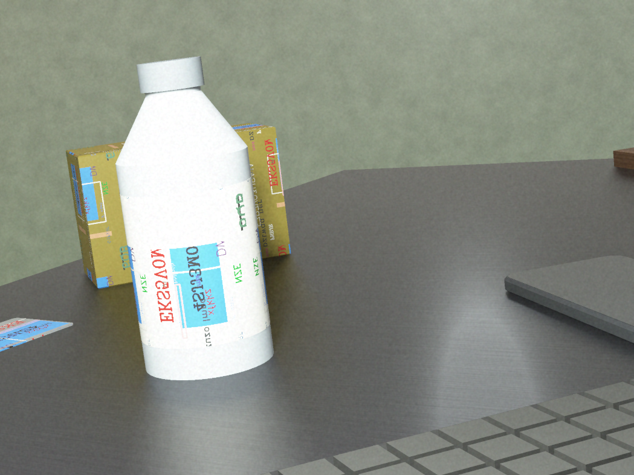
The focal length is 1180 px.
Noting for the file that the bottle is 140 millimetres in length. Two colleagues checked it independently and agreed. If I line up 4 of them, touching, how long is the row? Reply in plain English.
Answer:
It works out to 560 millimetres.
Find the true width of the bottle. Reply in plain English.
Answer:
59 millimetres wide.
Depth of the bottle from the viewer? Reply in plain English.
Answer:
511 millimetres from the camera.
